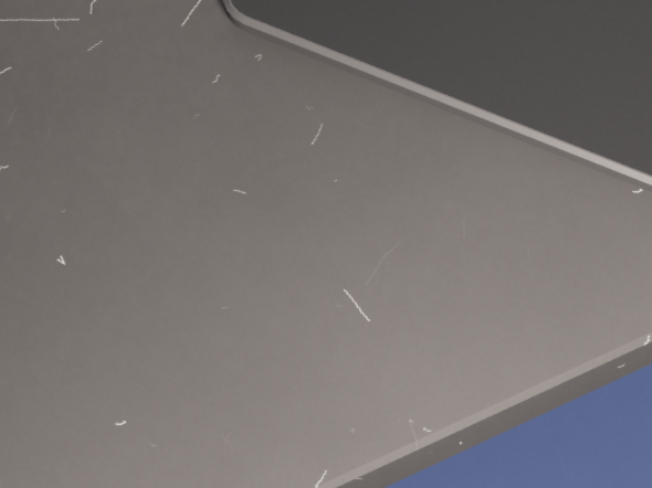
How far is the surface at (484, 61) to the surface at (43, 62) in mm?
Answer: 126
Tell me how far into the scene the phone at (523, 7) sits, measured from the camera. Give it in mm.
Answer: 636
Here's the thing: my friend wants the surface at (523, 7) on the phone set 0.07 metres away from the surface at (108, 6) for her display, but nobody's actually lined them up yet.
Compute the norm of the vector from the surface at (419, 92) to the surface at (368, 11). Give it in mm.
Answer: 28
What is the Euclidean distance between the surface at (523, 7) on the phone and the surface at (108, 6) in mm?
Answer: 120
